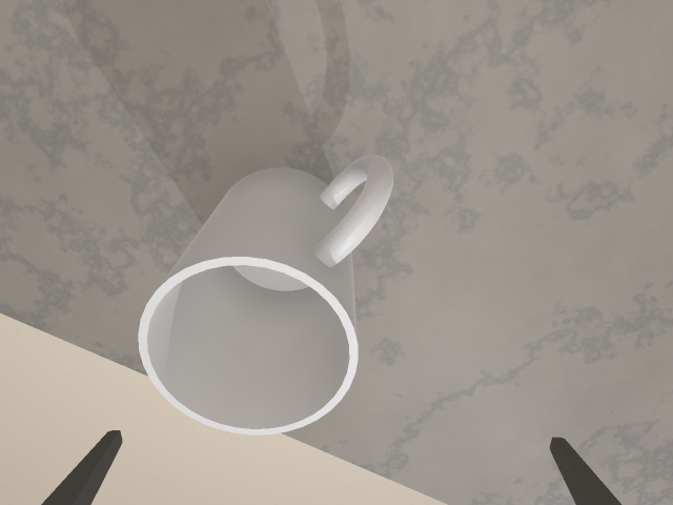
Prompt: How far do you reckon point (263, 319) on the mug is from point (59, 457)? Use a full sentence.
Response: In the real scene, point (263, 319) on the mug and point (59, 457) are separated by 163.4 centimeters, point to point.

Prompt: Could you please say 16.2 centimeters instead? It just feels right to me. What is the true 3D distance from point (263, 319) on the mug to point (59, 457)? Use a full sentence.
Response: A straight line from point (263, 319) on the mug to point (59, 457) would be 163.4 centimeters long.

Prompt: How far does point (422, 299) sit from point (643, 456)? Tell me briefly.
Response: Straight-line distance, point (643, 456) to point (422, 299): 21.4 centimeters.

